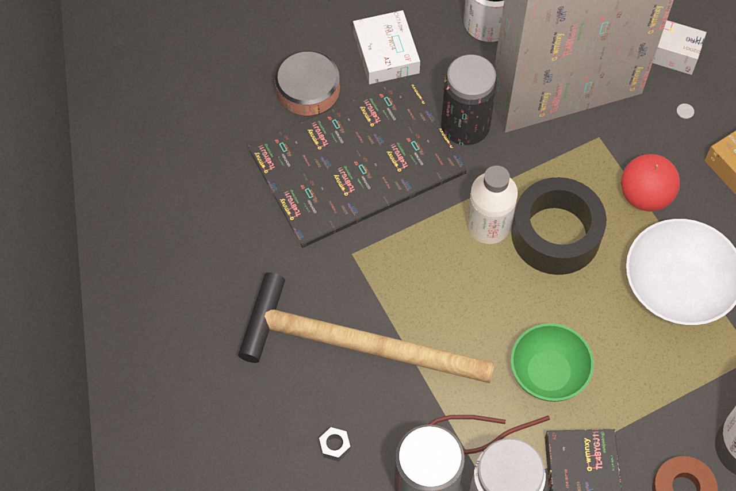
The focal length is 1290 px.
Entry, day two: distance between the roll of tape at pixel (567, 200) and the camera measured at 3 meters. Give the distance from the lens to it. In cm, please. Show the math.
Distance from the camera ≈ 300.0 cm (your figure)
Answer: 300.0 cm
